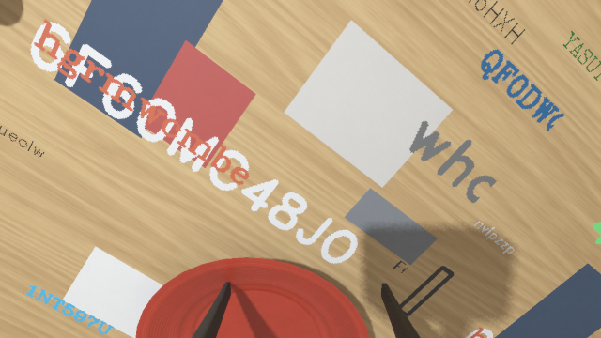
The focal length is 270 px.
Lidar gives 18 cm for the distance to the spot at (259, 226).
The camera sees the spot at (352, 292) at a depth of 19 cm.
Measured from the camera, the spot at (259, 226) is 18 cm away.
